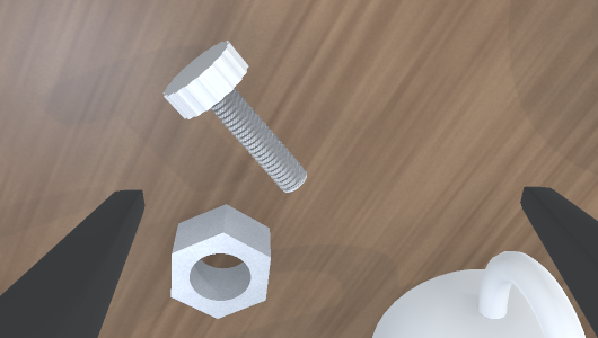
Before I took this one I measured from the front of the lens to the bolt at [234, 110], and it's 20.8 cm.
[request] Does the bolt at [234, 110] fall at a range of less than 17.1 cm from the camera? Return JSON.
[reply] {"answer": false}
